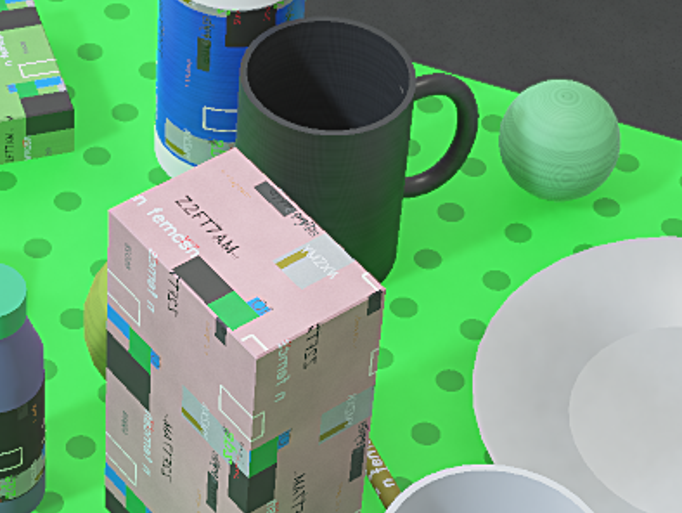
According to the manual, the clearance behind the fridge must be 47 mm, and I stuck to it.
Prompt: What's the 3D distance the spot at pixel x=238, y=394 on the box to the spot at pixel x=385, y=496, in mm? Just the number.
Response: 171

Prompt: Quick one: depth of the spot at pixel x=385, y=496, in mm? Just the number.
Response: 1149

